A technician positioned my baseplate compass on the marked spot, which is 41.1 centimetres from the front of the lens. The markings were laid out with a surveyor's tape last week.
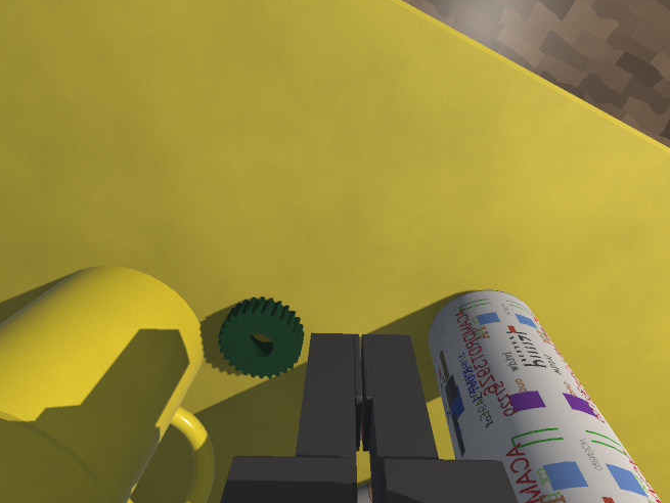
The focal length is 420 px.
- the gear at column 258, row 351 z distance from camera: 21.4 centimetres.
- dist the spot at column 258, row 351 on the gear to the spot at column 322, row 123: 11.8 centimetres.
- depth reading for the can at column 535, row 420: 12.5 centimetres.
